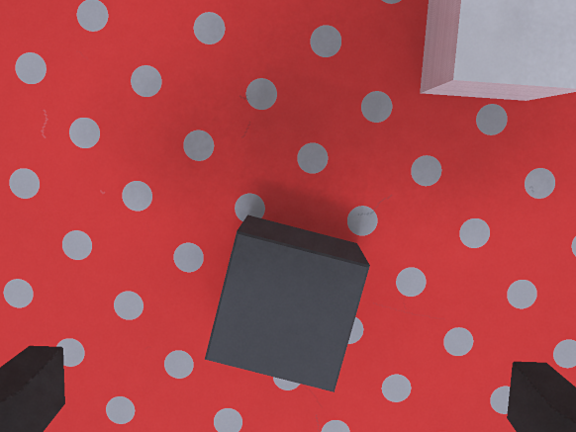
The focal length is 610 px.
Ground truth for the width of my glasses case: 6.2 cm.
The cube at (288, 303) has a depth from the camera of 23 cm.
